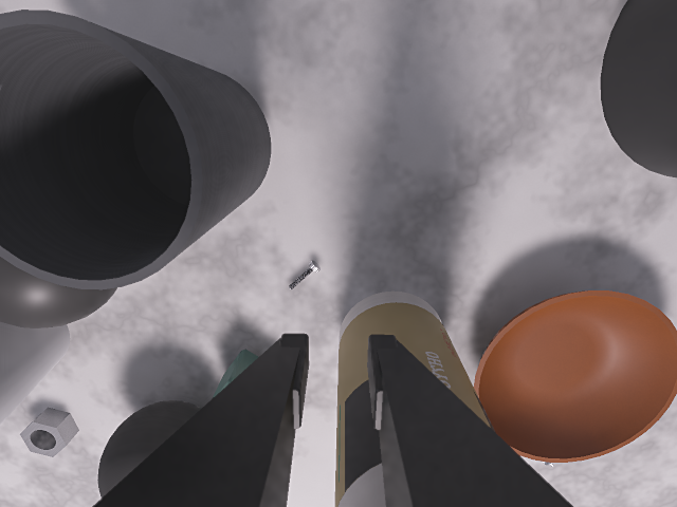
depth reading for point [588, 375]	239 mm
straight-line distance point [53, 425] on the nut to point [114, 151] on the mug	188 mm
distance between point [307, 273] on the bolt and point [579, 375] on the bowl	180 mm
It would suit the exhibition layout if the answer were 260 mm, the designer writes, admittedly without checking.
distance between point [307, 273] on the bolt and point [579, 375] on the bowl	180 mm
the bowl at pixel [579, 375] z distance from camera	239 mm
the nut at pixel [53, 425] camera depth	247 mm
